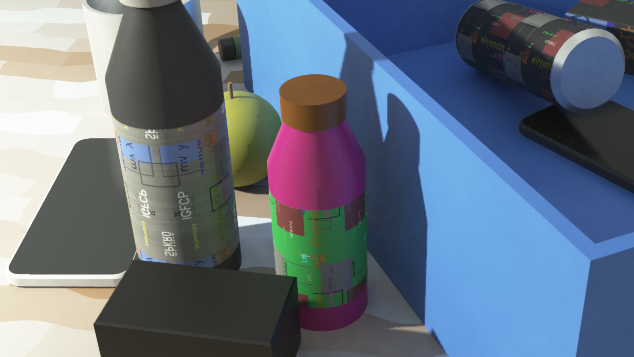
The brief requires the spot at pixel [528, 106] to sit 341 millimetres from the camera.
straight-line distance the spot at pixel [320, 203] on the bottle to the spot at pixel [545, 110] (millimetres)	254
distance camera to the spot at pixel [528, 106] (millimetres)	627
